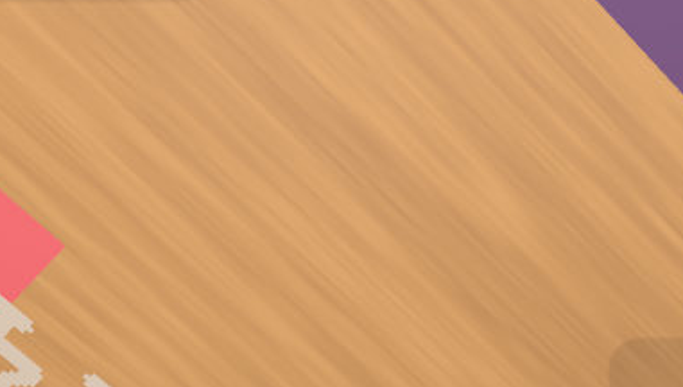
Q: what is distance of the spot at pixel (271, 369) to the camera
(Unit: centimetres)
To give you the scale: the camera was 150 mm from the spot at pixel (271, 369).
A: 15 centimeters
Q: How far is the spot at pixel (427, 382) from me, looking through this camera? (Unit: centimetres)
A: roughly 15 centimeters
